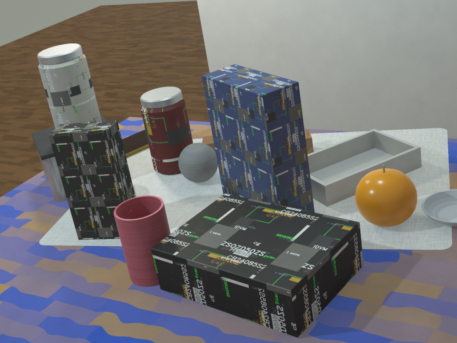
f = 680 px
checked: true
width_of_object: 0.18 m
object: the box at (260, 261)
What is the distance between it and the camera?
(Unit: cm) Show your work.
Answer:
Actual span ≈ 18.0 cm (your figure)
Edges: (157, 243), (346, 283)
Apparent span = √((346 − 157)² + (283 − 243)²) = 193 px
Distance = focal length × actual span ÷ apparent span = 680 × 18.0 ÷ 193 = 63.4 cm
